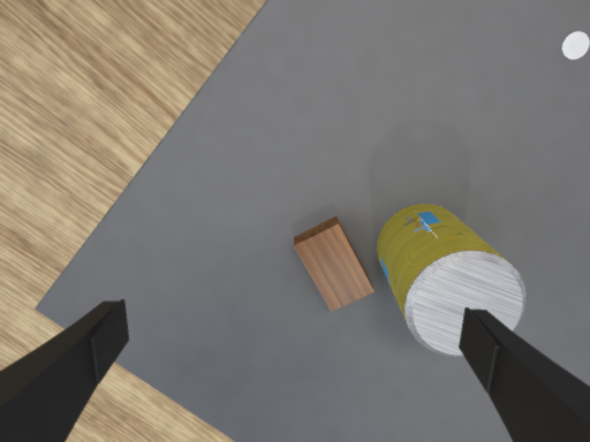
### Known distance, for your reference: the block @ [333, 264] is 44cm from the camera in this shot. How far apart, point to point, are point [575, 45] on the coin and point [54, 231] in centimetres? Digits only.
183

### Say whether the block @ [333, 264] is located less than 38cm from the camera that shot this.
nope

